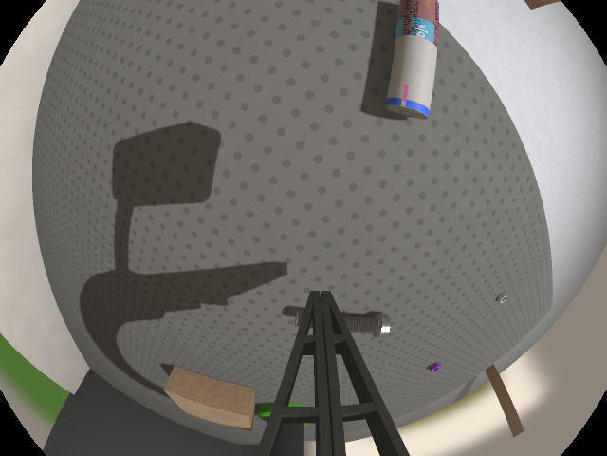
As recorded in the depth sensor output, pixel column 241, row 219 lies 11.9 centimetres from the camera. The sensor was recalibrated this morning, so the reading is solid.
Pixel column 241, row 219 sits 11.9 centimetres from the camera.
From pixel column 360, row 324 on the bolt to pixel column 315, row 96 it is 14.4 centimetres.
